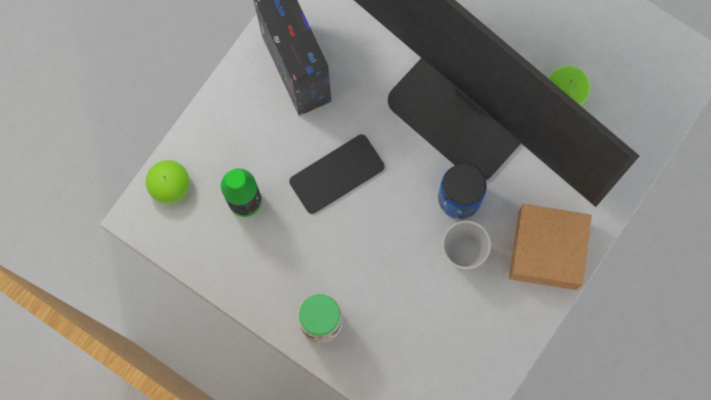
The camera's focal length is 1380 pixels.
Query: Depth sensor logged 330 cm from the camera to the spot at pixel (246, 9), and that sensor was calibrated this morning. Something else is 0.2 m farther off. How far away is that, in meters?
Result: 3.5
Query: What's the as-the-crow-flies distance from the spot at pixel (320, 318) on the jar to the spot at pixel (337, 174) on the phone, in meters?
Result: 0.27
